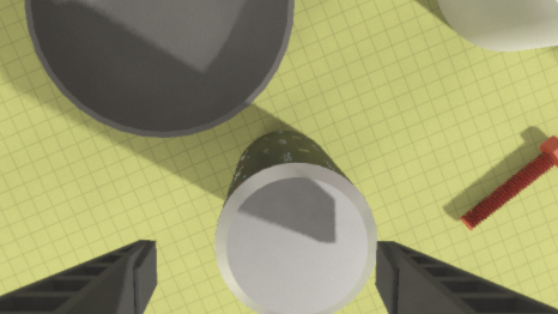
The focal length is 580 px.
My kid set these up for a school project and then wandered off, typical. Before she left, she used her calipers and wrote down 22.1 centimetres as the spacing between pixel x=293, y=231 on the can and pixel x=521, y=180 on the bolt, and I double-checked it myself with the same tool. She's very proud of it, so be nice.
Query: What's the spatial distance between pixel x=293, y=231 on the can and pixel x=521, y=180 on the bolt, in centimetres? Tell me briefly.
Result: The stated value is 22.1 centimetres.
